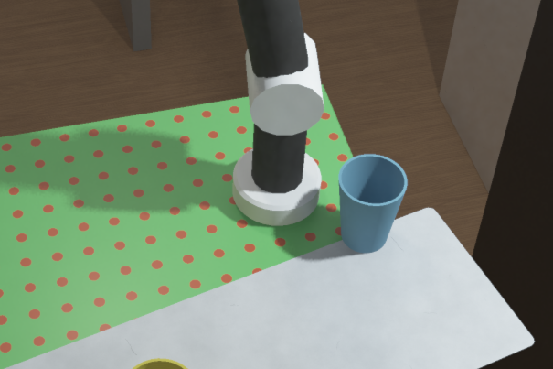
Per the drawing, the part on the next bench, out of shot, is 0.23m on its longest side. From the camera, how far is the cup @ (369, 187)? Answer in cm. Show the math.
Actual span ~ 10.7 cm
Endpoints: (348, 245), (381, 156)
Apparent span = sqrt((381 - 348)**2 + (245 - 156)**2) = 95 px
Focal length ~ 1240 px
Distance = focal length * actual span / apparent span = 1240 * 10.7 / 95 = 139.7 cm
